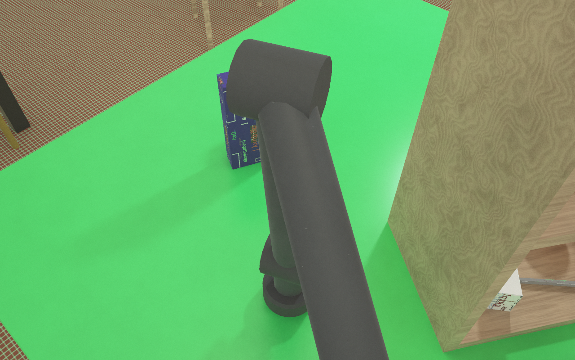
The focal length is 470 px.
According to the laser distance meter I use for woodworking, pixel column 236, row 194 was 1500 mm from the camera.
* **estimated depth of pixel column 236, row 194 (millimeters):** 1500
